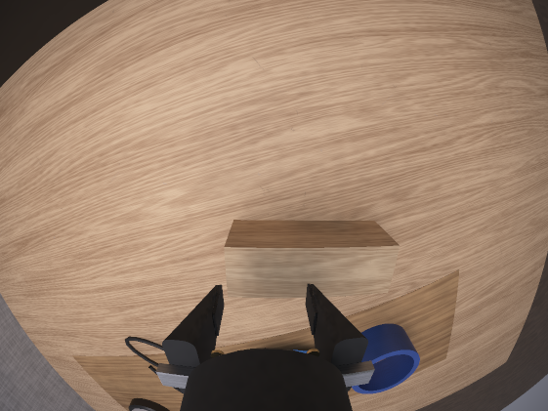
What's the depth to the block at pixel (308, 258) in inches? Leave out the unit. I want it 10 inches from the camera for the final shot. 7.4
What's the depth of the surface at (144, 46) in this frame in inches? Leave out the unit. 7.3
